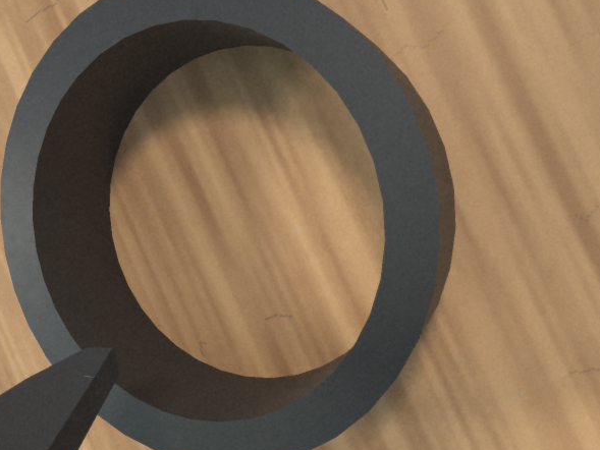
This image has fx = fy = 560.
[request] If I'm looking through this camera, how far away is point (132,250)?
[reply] approx. 5.6 inches
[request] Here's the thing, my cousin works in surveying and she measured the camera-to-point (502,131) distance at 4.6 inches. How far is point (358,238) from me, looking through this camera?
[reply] approx. 5.1 inches
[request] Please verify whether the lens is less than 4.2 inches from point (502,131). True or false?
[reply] false
